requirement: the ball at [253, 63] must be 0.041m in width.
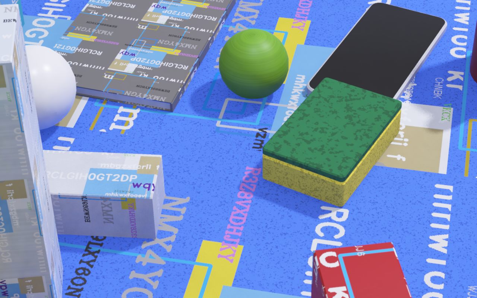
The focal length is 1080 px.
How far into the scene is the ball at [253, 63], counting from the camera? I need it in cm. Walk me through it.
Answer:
Physical size ≈ 5.6 cm
Edge pixels: (218, 63), (288, 63)
Apparent size = 288 - 218 = 70 px
Depth = focal length · physical size / apparent size = 1080 · 5.6 / 70 = 86.4 cm
